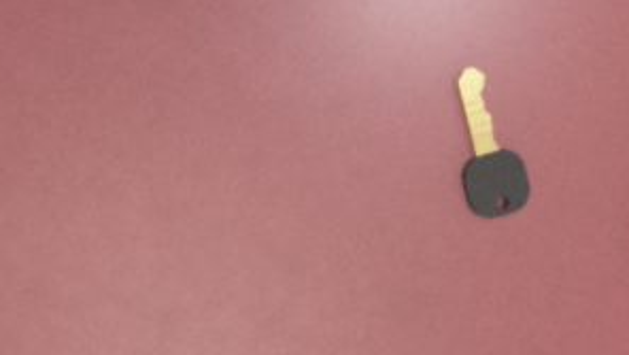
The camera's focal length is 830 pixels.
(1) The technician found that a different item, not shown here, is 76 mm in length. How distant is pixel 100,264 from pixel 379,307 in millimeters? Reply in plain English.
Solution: It's about 82 mm.
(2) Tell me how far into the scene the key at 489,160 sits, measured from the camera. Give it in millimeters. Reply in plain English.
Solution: Approximately 251 mm.
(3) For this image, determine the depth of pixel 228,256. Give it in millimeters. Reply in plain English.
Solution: 243 mm, roughly.
